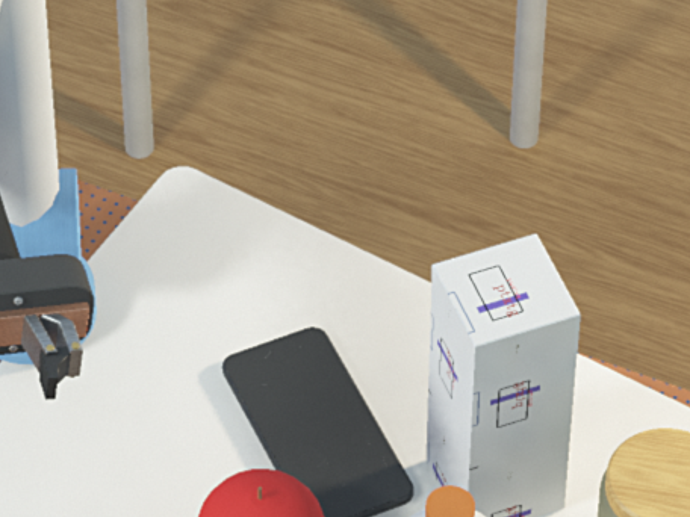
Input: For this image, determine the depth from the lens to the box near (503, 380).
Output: The range from the camera to the box near (503, 380) is 2.42 meters.
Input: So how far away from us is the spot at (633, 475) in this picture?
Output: Relative to the camera, the spot at (633, 475) sits at a depth of 2.39 meters.
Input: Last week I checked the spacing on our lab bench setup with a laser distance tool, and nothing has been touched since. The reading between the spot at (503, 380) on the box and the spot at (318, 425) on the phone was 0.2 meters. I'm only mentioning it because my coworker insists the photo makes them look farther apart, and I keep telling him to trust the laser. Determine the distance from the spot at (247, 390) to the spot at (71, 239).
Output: The straight-line distance between the spot at (247, 390) and the spot at (71, 239) is 0.16 meters.
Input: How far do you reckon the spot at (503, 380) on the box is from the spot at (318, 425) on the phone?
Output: The distance from the spot at (503, 380) on the box to the spot at (318, 425) on the phone is 0.2 meters.
